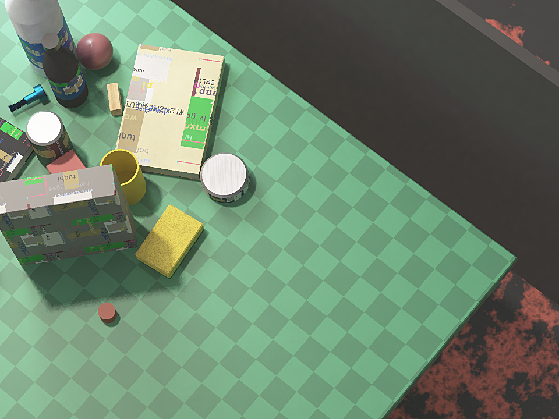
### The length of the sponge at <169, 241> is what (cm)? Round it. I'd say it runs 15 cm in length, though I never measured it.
about 11 cm

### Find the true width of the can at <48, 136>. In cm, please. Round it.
about 7 cm

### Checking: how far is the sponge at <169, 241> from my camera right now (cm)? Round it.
about 369 cm

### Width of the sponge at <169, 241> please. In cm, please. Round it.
about 8 cm

